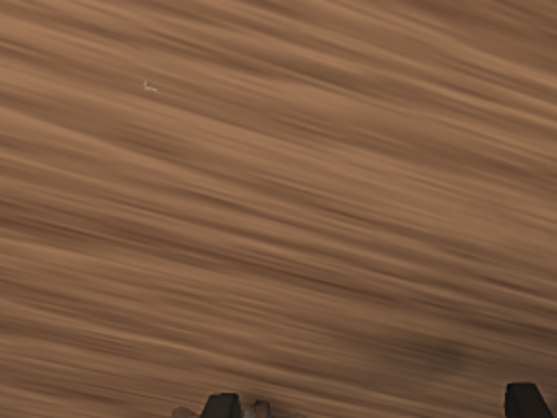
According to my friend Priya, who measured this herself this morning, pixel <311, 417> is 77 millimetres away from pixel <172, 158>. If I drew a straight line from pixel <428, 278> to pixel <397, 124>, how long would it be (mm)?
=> It comes to 38 millimeters.
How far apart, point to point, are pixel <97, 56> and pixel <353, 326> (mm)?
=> Straight line: 79 millimeters.
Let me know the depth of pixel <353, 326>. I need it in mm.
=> That's 144 millimeters.
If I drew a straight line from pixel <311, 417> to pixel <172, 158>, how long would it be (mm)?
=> I get 77 millimeters.
